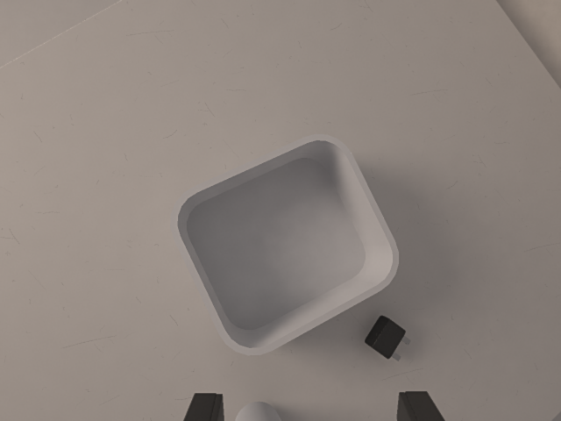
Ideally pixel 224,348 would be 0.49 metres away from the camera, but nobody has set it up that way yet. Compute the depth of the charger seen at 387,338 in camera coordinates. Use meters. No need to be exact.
0.4 metres
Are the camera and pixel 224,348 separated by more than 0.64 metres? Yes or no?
No
